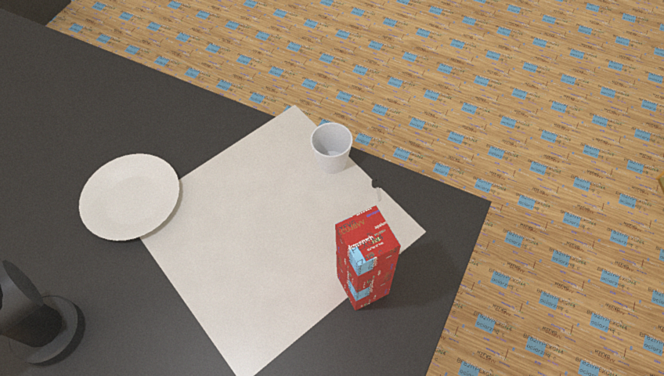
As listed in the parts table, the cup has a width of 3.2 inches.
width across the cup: 3.2 inches
